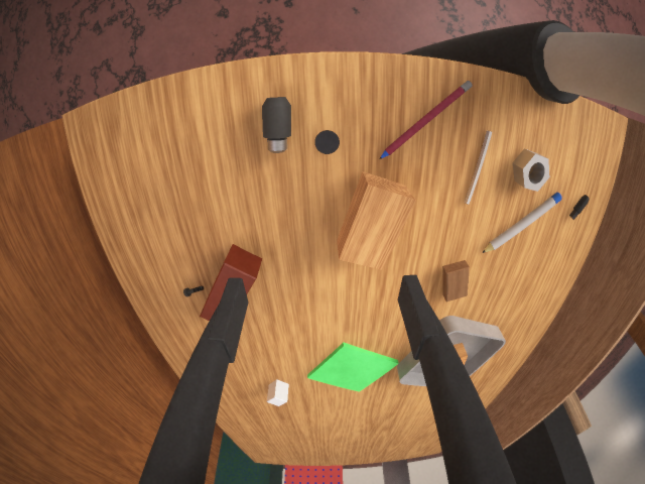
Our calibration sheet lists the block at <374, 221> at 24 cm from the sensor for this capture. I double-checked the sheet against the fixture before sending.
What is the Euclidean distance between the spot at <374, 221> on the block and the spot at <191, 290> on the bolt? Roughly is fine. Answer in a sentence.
I get 24 cm.

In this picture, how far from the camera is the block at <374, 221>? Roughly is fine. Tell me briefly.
24 cm, going by the figure you gave.

